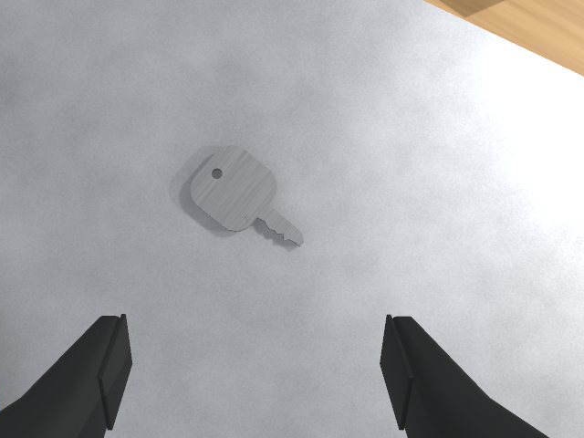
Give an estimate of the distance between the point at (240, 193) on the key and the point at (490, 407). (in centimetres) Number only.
12.2

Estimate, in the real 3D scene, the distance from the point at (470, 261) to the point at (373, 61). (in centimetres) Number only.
8.6

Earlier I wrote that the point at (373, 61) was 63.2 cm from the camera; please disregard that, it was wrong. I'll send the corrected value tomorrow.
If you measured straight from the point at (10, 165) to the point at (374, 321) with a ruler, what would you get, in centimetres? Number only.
14.9

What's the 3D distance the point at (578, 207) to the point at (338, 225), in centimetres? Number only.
9.3

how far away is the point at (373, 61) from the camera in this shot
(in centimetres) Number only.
20.8

